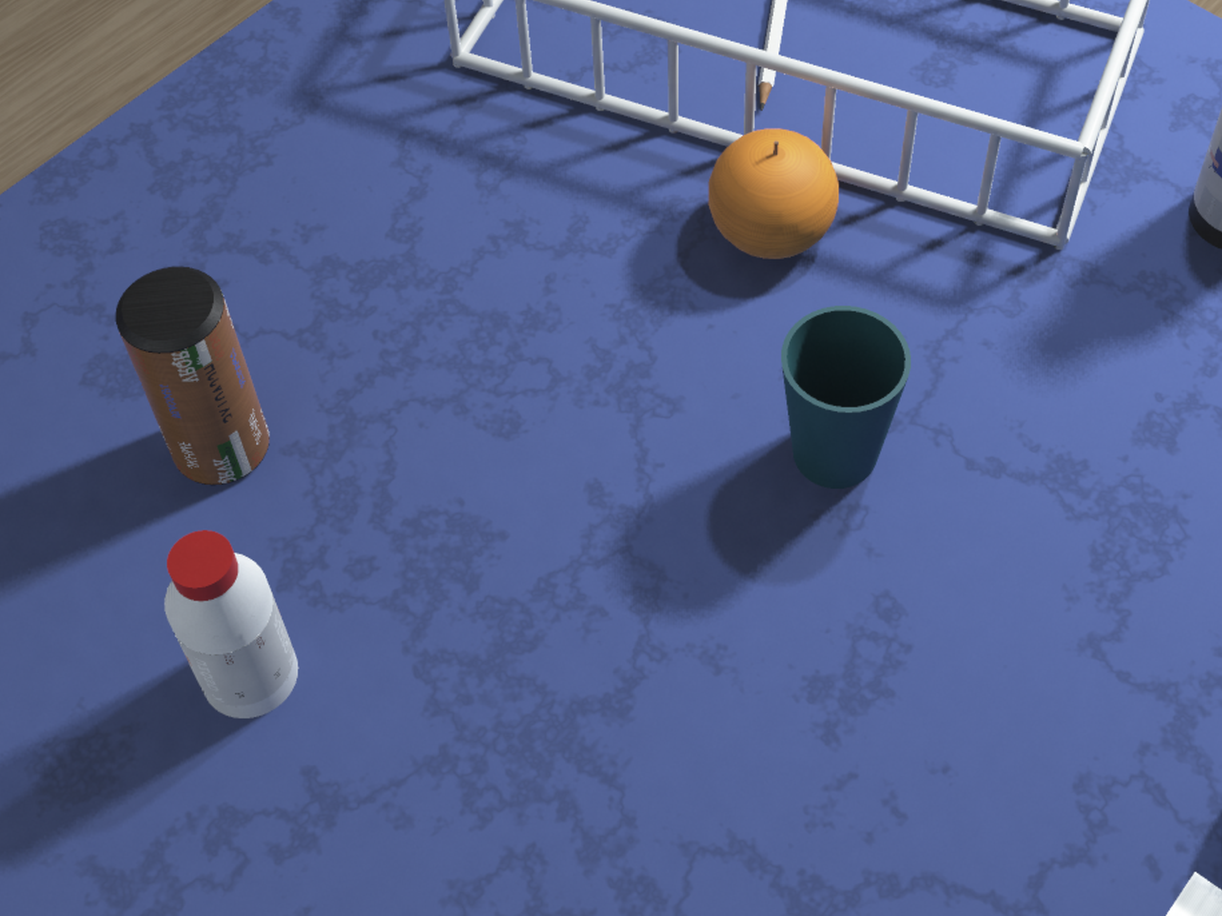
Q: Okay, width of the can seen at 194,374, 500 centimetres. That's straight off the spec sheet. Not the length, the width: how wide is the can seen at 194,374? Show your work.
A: 500 centimetres can't be right, so I'll go by the picture.
Depth: about 96.0 cm
Edge pixels: (146, 395), (242, 356)
Size in pixels = sqrt((242 - 146)^2 + (395 - 356)^2) = 104 px
Focal length: about 1890 px
Physical size = depth * size in pixels / focal length = 96.0 * 104 / 1890 = 5.3 cm
